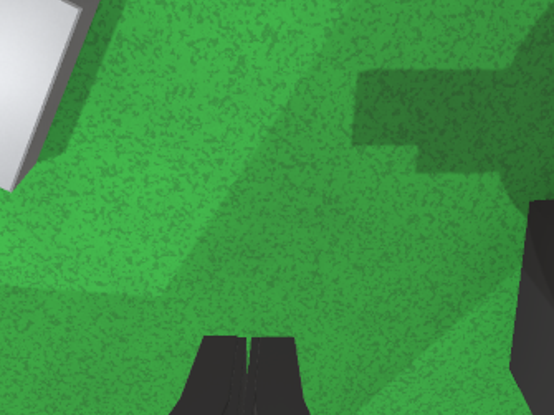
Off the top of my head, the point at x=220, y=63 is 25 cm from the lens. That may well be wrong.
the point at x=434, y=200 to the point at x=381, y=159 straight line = 2.6 cm
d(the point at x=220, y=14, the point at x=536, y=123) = 11.3 cm
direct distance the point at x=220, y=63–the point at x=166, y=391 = 13.9 cm
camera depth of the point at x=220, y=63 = 21.3 cm
